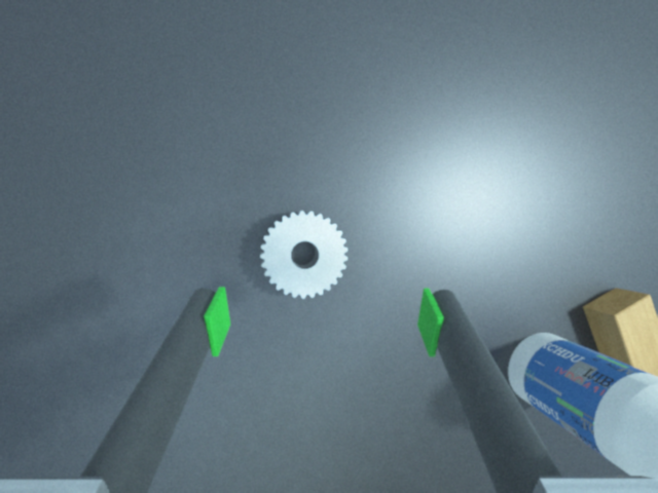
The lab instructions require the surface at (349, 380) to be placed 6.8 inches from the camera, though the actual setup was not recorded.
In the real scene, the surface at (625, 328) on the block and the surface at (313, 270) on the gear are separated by 8.5 inches, point to point.
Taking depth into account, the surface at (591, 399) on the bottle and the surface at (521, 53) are 8.5 inches apart.
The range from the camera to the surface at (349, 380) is 8.7 inches.
